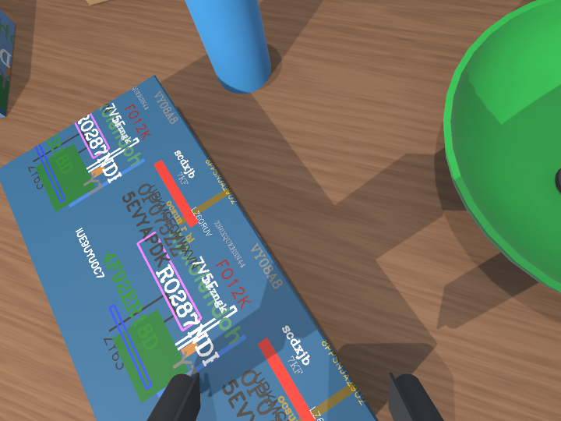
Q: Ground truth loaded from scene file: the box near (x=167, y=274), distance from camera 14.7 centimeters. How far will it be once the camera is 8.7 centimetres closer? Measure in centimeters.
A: 6 centimetres
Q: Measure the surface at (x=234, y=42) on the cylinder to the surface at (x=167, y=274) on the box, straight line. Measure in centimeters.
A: 10.2 centimetres
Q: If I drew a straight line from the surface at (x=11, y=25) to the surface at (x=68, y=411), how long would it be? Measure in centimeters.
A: 22 centimetres
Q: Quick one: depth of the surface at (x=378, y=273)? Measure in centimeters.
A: 16.6 centimetres
